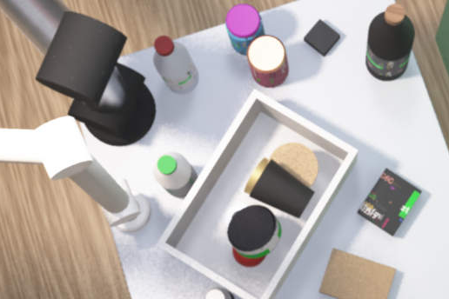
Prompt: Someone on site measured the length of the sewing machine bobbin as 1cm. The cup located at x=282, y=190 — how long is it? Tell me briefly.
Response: Roughly 9cm.

